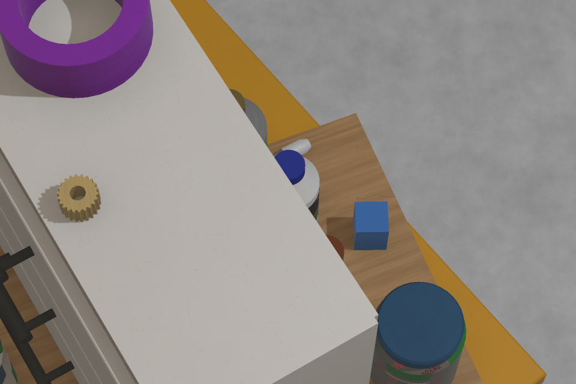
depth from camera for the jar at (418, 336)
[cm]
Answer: 143.1 cm
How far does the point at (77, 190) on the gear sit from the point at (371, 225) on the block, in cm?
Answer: 45.4 cm
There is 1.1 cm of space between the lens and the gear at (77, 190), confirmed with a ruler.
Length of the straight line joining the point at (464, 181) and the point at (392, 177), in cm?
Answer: 11.5 cm
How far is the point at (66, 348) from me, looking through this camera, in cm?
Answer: 142.3 cm
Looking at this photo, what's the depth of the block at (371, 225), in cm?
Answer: 154.9 cm
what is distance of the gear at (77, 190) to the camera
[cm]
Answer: 1.1 cm can't be right. It looks like about 115.7 cm.
